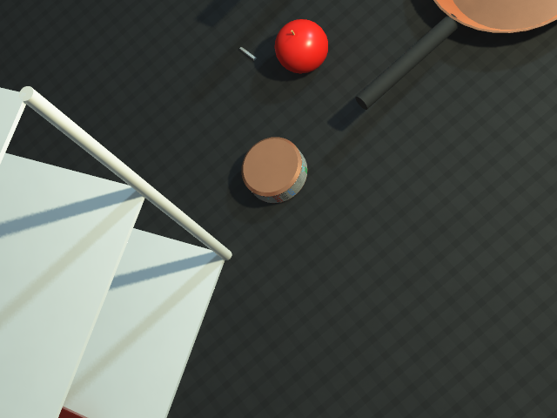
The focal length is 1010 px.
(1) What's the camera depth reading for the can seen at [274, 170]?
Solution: 133.7 cm
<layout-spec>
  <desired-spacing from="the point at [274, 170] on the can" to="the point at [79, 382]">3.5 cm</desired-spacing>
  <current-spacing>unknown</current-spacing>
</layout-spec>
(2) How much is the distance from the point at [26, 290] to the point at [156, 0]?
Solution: 58.3 cm
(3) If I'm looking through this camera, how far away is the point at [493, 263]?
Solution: 123.9 cm
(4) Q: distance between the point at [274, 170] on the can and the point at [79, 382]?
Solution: 38.8 cm
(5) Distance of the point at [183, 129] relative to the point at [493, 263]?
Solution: 48.5 cm
